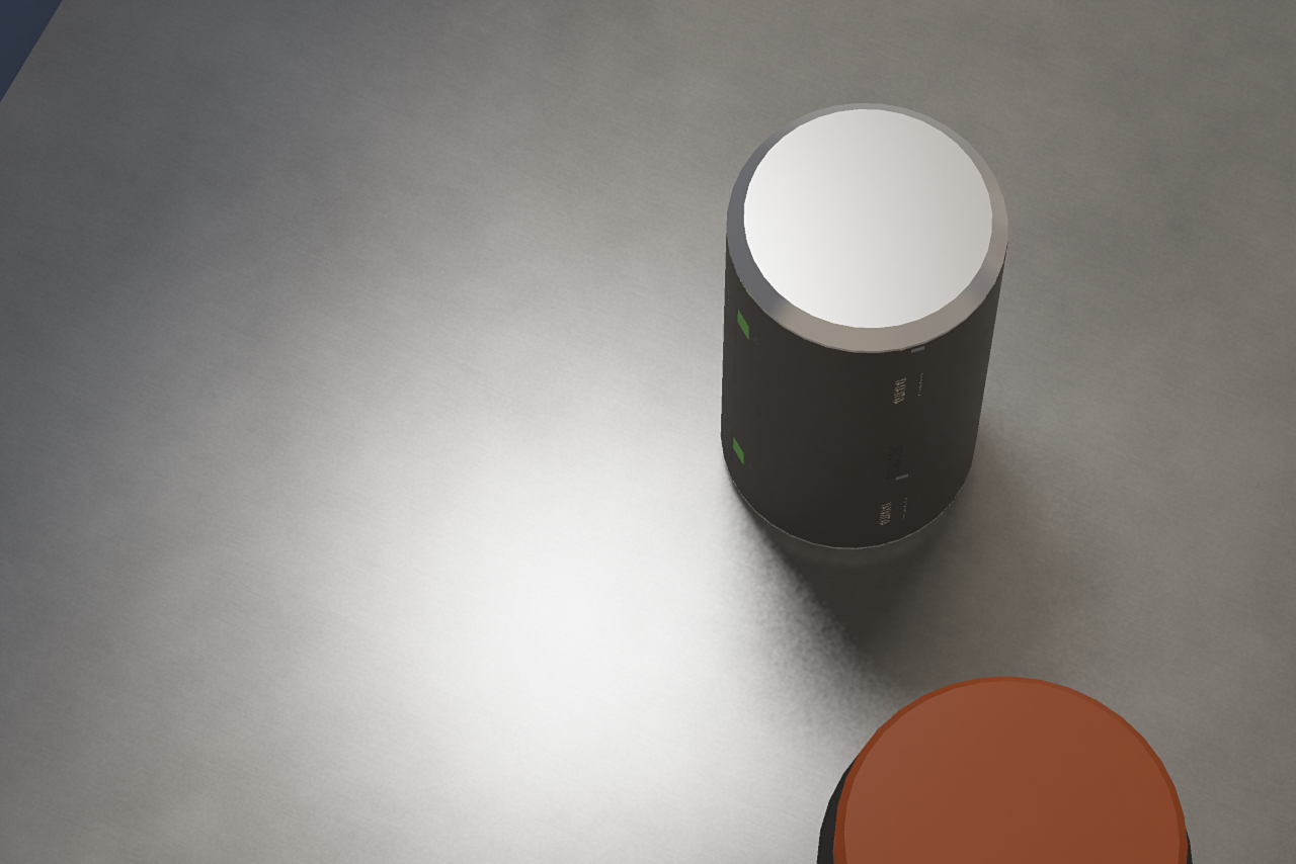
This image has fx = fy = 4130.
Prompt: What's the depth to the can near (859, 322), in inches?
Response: Around 37.5 inches.

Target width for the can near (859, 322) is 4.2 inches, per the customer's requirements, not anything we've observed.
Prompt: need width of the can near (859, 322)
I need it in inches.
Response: roughly 2.5 inches

